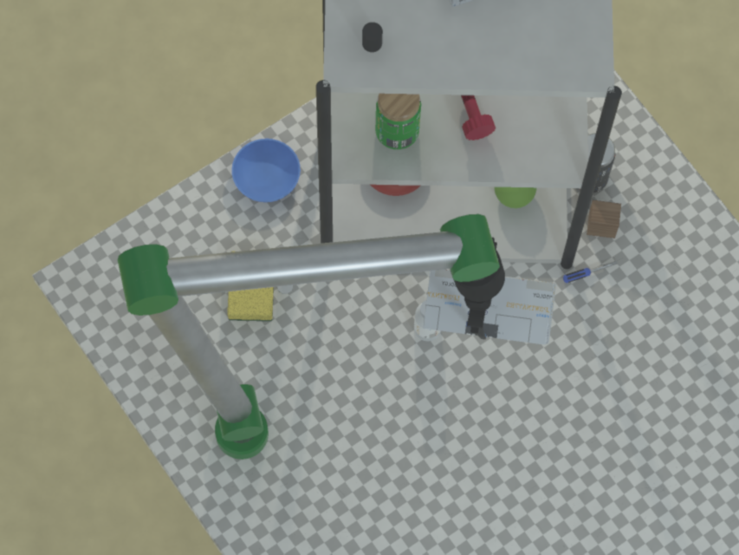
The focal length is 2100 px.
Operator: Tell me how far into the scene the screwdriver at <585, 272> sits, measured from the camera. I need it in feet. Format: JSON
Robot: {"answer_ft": 11.2}
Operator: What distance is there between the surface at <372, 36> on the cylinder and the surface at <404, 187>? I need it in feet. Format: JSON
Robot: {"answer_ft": 2.2}
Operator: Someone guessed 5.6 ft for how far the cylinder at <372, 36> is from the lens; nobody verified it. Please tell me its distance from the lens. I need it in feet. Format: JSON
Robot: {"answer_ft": 9.2}
